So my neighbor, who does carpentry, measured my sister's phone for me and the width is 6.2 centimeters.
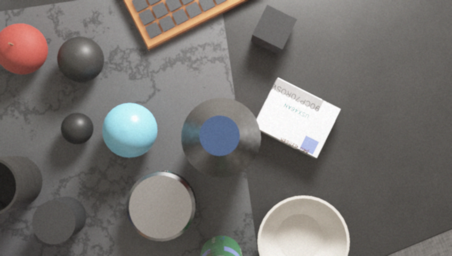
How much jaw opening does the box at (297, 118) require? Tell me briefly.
Around 8.8 centimeters, I'd say.
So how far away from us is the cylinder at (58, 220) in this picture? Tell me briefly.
The camera is 65.2 centimeters from the cylinder at (58, 220).
